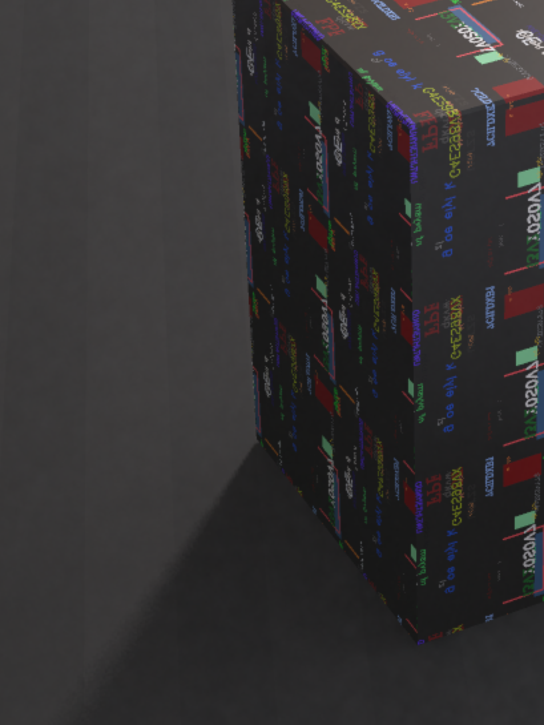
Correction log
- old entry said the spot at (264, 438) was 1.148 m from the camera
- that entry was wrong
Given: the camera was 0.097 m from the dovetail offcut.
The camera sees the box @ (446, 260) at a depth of 0.651 m.
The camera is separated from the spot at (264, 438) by 0.787 m.
